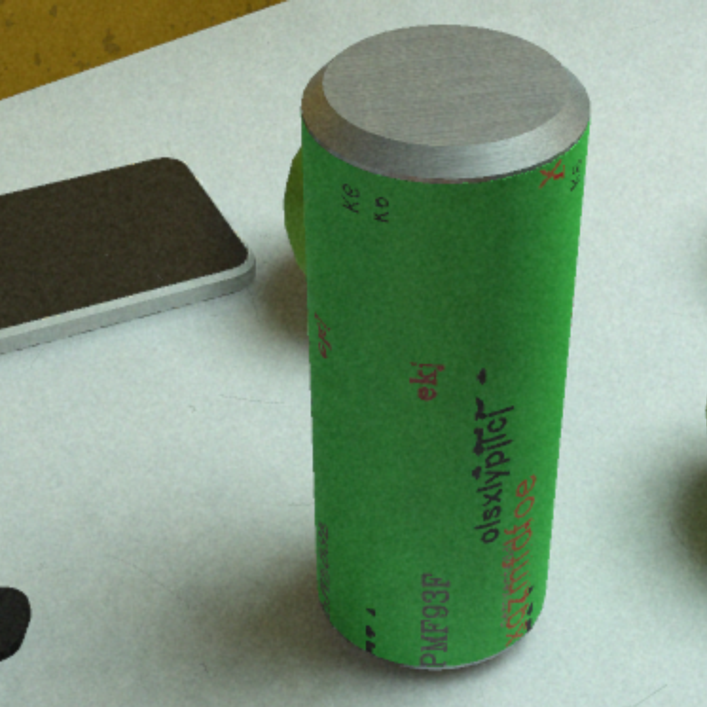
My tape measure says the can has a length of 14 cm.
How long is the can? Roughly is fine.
14 cm
